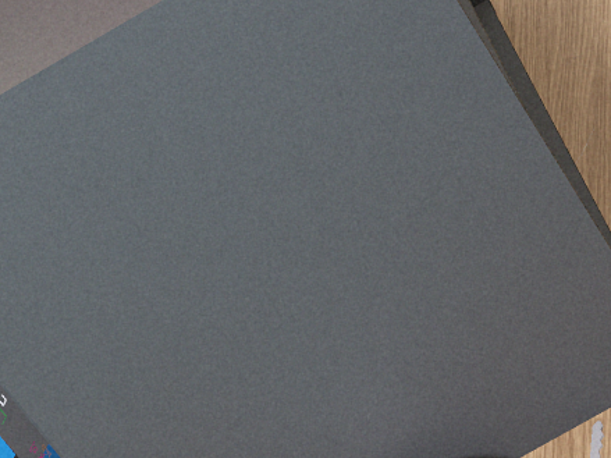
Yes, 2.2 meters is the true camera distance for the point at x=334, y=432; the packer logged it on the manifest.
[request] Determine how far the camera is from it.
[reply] 2.2 meters.
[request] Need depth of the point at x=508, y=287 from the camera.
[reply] 2.17 meters.
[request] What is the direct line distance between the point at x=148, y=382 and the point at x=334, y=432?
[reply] 0.12 meters.
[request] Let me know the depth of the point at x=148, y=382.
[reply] 2.13 meters.
